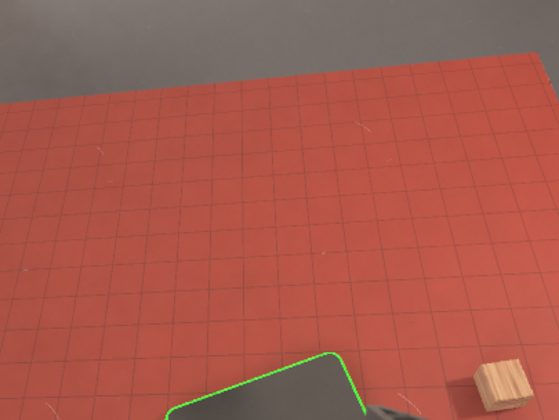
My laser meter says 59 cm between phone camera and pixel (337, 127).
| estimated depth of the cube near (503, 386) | 41.2 cm |
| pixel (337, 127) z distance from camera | 59 cm |
